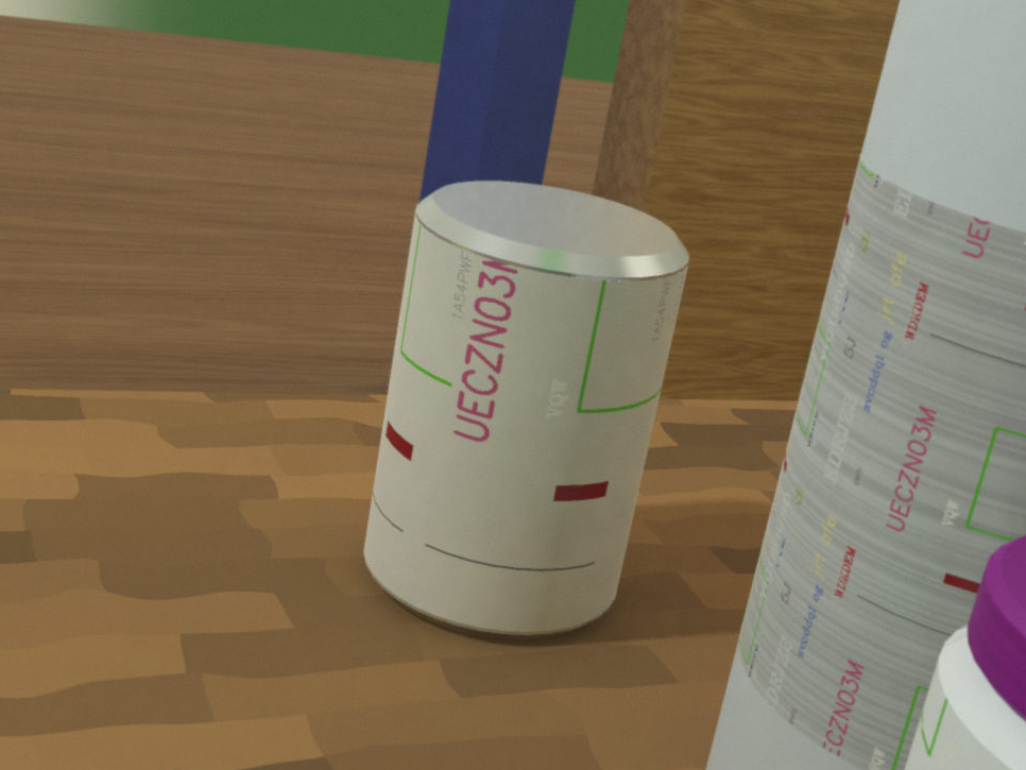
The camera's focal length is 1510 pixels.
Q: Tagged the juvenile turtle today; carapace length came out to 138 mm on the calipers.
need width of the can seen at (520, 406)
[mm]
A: ~71 mm
